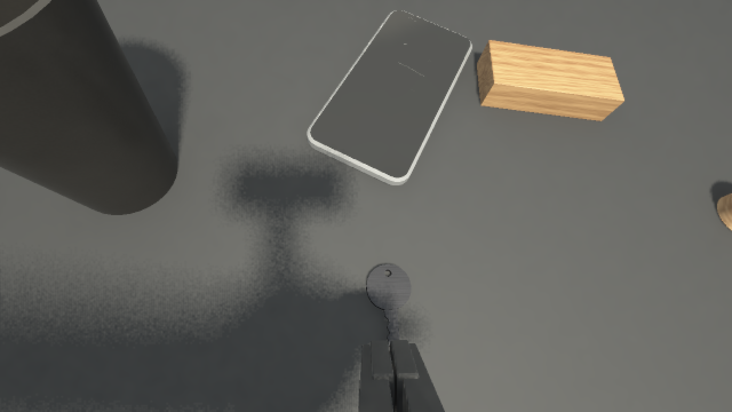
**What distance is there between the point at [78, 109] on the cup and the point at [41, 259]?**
106 mm.

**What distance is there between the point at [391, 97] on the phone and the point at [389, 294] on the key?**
134 mm.

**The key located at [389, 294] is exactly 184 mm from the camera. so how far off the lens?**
184 mm.

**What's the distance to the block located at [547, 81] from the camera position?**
237 mm.

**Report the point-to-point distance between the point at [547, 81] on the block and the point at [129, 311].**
291 mm.

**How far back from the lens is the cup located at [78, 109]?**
120 mm.

